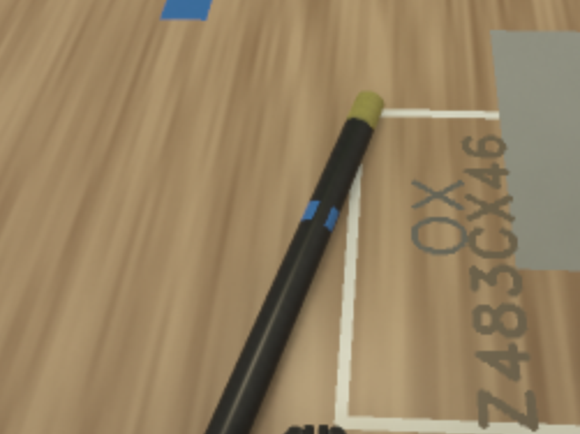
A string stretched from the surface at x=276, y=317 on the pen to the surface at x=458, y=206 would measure 2.2 in.
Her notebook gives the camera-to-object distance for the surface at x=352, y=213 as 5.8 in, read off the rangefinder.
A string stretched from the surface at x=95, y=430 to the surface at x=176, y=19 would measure 4.9 in.
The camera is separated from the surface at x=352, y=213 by 5.8 in.
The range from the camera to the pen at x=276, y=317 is 5 in.
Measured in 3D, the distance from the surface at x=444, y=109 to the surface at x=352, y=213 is 1.7 in.
